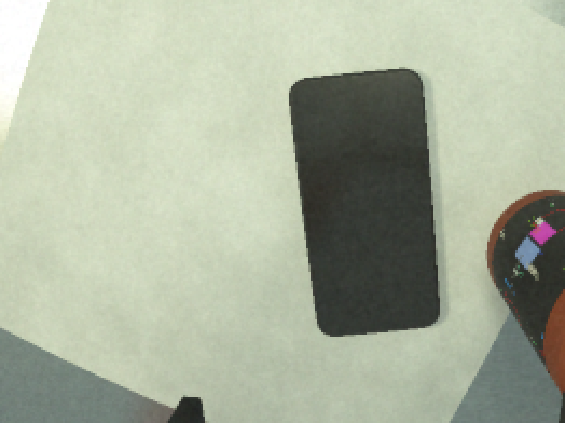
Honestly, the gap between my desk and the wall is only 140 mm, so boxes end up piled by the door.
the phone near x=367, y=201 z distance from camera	309 mm
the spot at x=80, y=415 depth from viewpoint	374 mm
